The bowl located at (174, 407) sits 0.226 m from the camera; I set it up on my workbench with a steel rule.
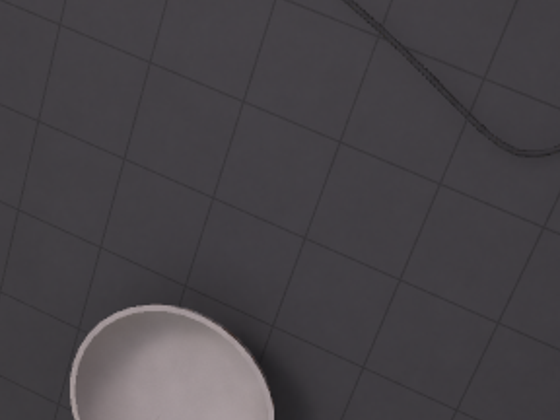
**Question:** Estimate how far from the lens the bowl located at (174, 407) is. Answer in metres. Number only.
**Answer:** 0.226

